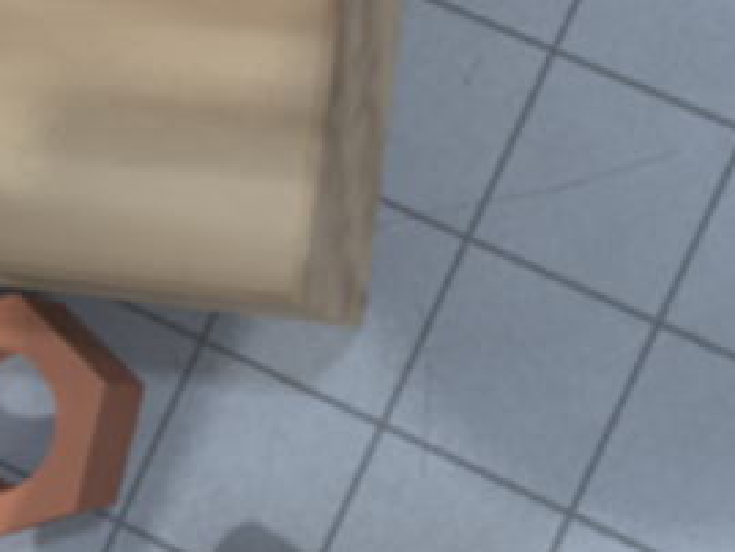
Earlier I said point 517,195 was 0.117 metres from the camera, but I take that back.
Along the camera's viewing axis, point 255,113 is 0.091 metres out.
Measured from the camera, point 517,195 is 0.114 metres away.
